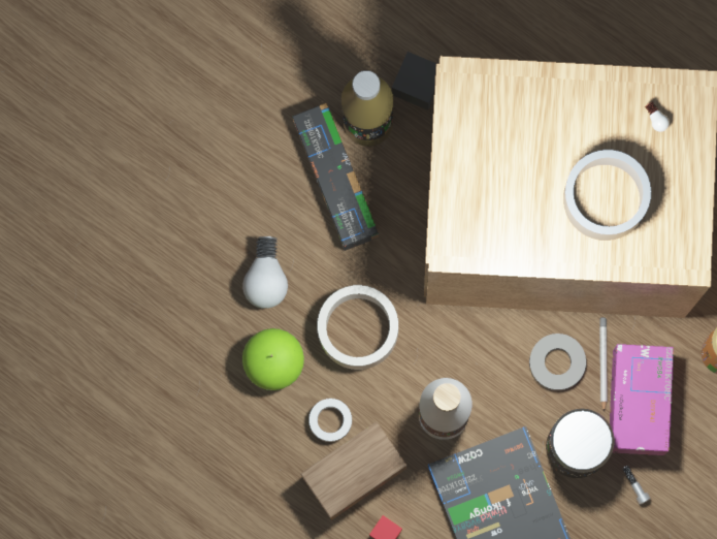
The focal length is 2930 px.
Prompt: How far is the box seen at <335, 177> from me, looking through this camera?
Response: 3.48 m

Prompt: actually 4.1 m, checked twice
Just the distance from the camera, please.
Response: 4.1 m

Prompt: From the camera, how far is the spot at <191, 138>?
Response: 4.16 m

